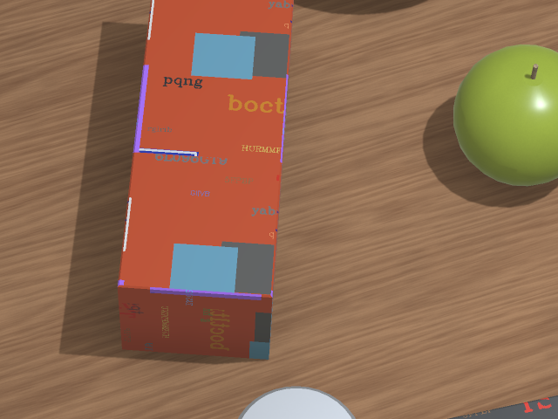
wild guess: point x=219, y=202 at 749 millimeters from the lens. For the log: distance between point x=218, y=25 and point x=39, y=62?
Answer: 120 millimeters.
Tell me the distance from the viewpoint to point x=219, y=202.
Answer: 1007 millimeters.
